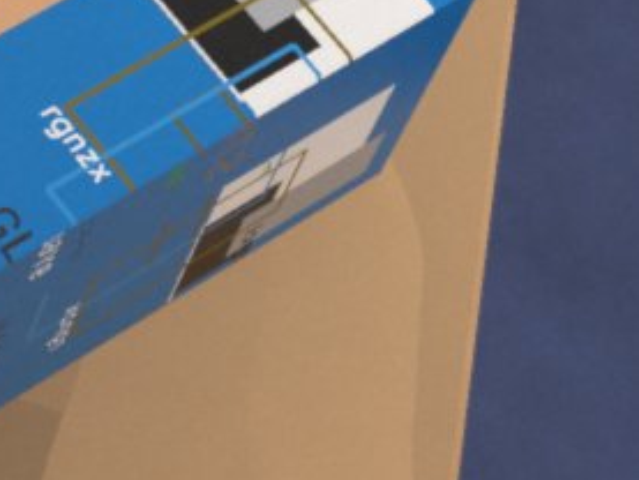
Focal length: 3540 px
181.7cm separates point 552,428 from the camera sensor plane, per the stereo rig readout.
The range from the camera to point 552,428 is 181.7cm.
